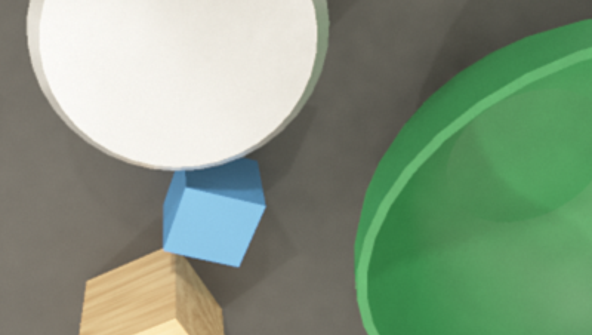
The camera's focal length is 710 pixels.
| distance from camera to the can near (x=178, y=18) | 19.3 cm |
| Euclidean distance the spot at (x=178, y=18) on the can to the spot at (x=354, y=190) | 11.1 cm |
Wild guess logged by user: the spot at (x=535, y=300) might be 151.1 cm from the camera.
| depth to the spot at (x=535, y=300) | 29.3 cm |
